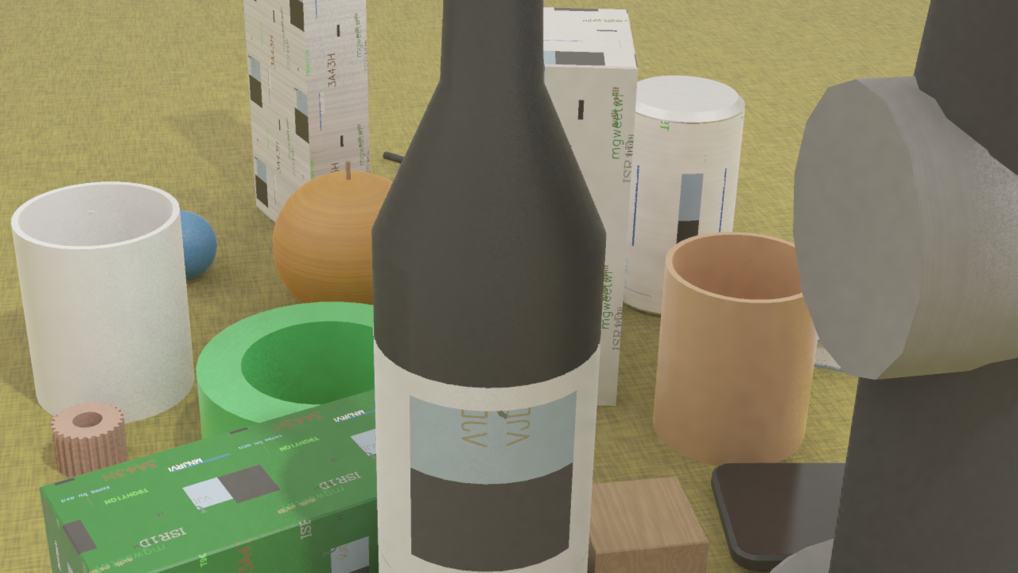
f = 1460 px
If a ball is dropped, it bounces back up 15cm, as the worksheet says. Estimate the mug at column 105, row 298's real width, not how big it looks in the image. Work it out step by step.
Distance ≈ 69.8 cm
Edges: (23, 310), (187, 295)
Span in the image = sqrt((187 - 23)^2 + (310 - 295)^2) = 165 px
Actual span = distance * span in the image / focal length = 69.8 * 165 / 1460 = 7.9 cm
